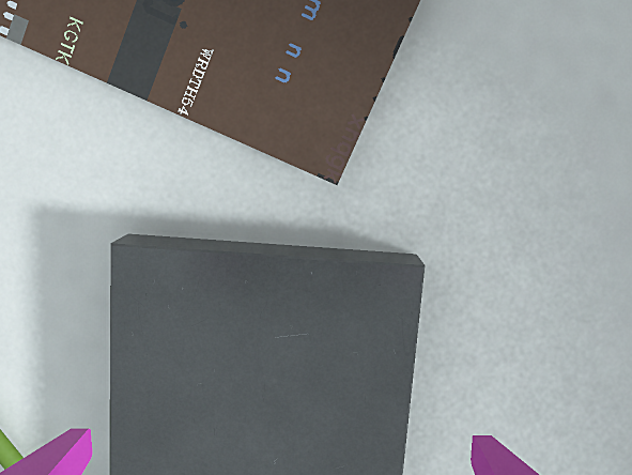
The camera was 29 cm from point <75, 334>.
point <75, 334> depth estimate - 29 cm.
